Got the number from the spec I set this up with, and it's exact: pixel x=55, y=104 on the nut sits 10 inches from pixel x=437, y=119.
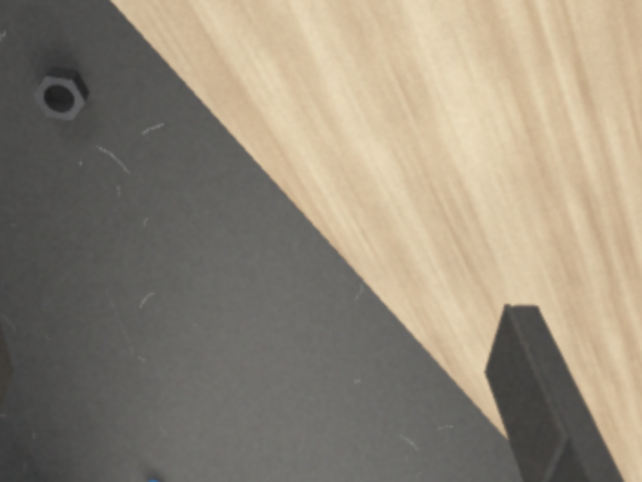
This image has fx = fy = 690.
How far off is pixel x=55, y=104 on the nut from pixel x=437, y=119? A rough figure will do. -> 10 inches
